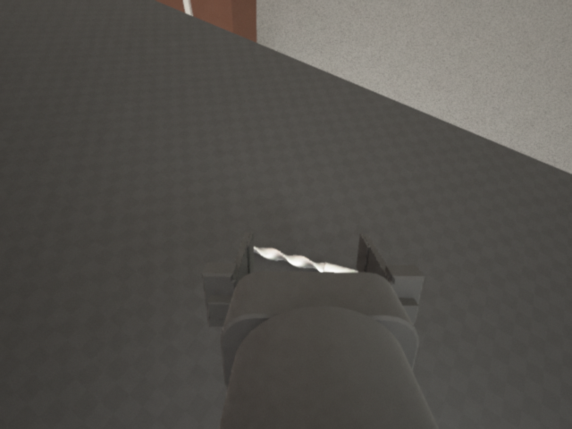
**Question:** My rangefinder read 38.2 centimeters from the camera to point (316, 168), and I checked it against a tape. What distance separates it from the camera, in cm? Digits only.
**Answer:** 38.2

